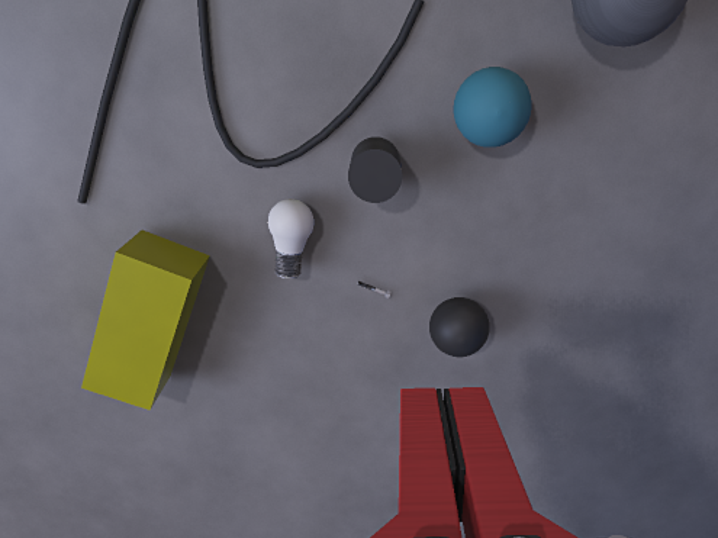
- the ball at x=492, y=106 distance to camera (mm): 297
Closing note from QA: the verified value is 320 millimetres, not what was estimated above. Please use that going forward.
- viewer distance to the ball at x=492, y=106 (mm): 320
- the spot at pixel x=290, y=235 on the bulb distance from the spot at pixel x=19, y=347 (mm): 242
